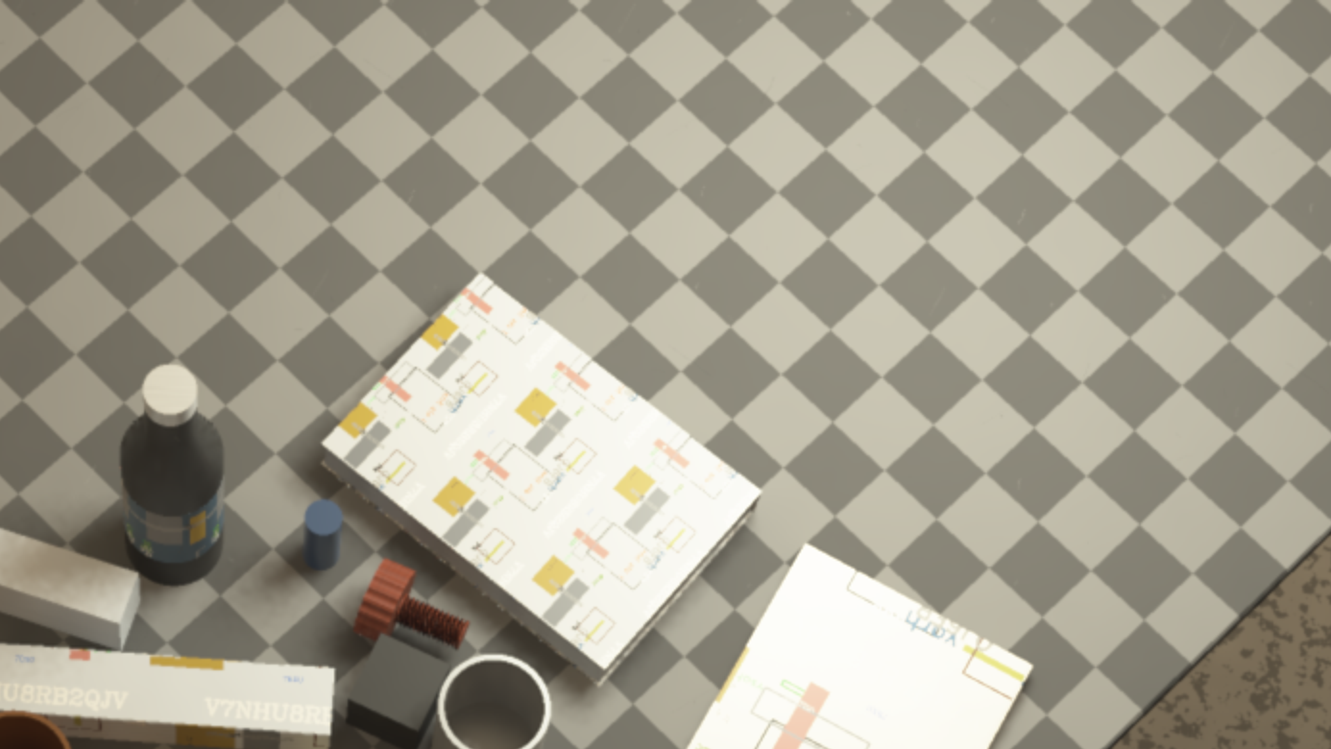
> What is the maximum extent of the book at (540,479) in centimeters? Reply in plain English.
Approximately 22 cm.
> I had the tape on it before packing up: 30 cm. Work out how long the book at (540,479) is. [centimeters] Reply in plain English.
I'll go with the given 30 cm.
